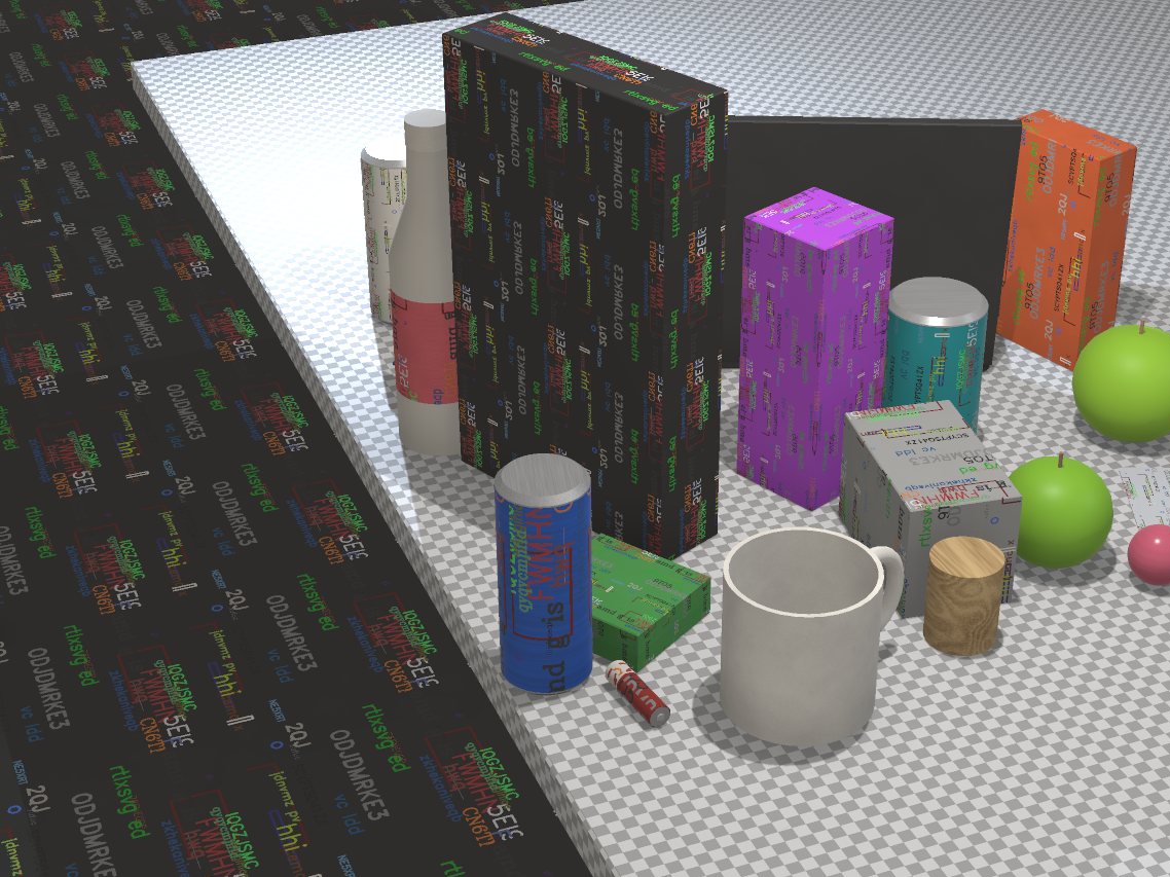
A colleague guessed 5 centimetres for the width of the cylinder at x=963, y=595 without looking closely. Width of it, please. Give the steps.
Distance from the camera ≈ 127.3 cm
Edges: (927, 592), (999, 599)
Apparent size = √((999 - 927)² + (599 - 592)²) = 72 px
Focal length ≈ 2190 px
Real size = distance from the camera × apparent size / focal length = 127.3 × 72 / 2190 = 4.2 cm
